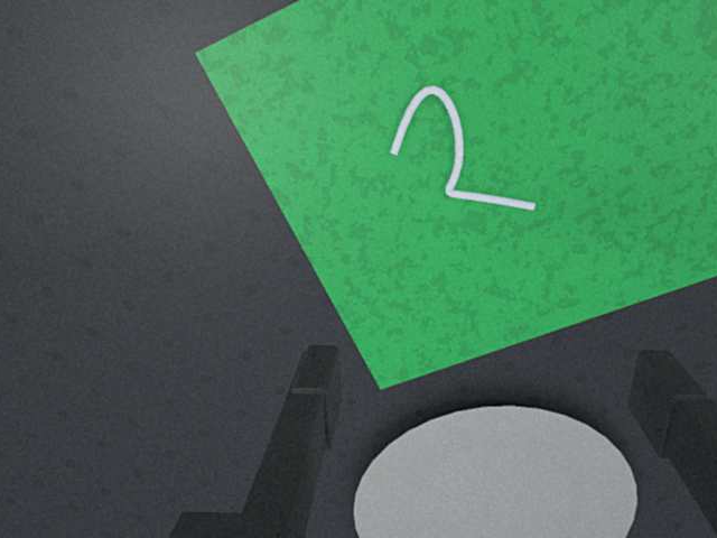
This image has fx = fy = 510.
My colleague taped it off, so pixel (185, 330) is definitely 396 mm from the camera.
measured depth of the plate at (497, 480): 435 mm
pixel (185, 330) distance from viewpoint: 396 mm
